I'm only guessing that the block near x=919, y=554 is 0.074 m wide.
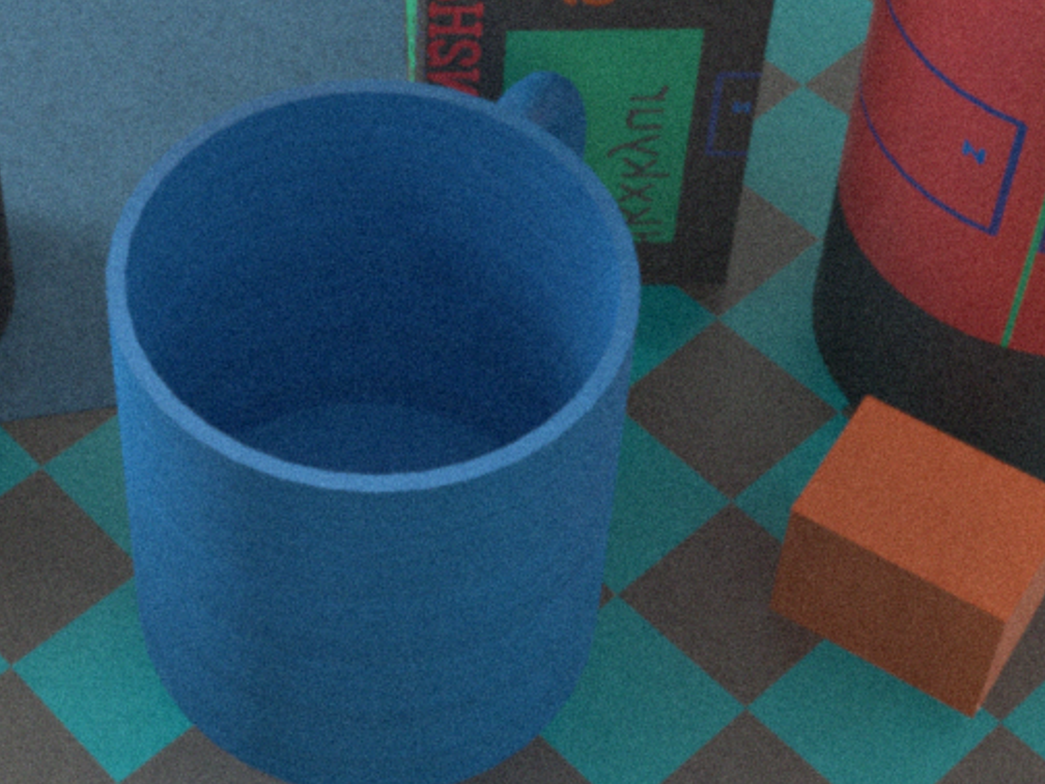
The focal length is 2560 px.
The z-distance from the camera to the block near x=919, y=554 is 0.44 m.
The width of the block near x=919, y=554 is 0.043 m.
